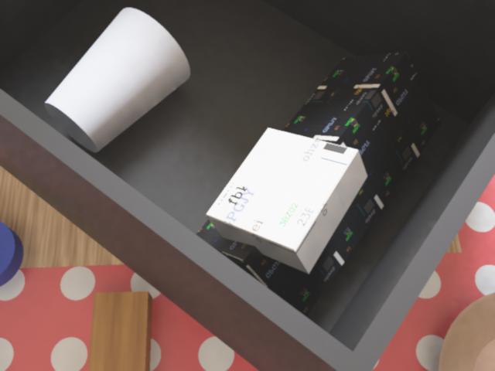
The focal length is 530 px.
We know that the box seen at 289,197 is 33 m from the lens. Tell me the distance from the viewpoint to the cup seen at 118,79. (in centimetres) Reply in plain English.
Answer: Roughly 42.4 centimetres.
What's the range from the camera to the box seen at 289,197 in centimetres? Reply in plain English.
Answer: It looks closer to 33 centimetres, so I'd double-check that 33 m.
